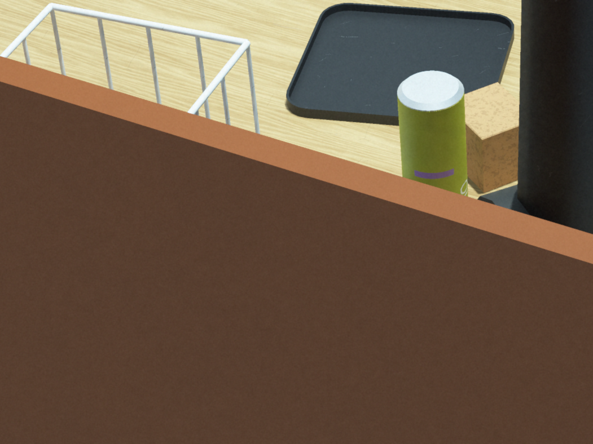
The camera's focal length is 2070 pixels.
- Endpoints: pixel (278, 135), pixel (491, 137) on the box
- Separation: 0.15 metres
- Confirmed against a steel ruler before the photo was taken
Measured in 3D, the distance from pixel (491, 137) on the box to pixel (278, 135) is 0.15 metres.
